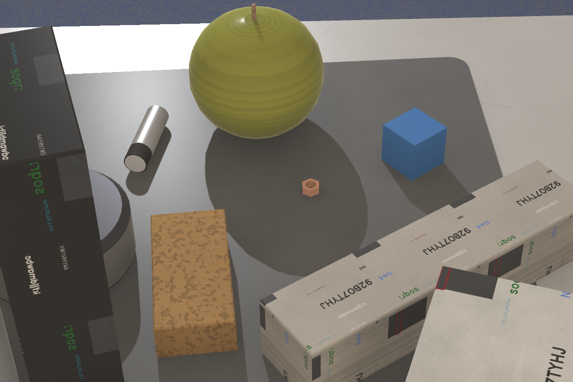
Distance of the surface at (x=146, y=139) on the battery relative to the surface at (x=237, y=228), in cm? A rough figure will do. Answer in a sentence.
They're about 9 cm apart.
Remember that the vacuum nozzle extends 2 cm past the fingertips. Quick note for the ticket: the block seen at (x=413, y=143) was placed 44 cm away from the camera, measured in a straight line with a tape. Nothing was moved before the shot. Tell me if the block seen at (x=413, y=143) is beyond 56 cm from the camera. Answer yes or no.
No.
